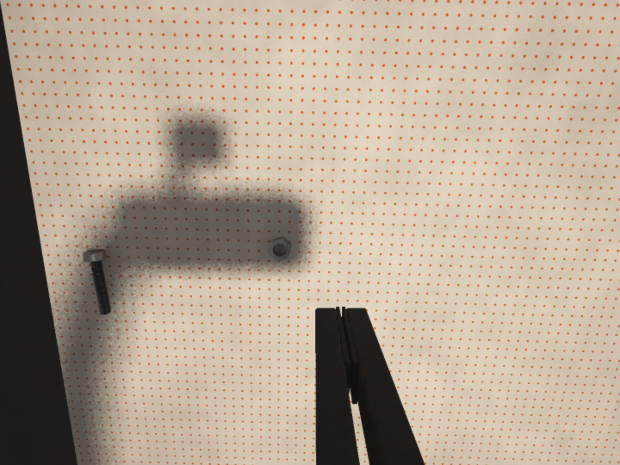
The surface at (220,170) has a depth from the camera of 23.5 cm.
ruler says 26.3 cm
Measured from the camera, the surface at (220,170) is 26.3 cm away.
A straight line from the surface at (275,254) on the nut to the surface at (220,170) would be 8.5 cm long.
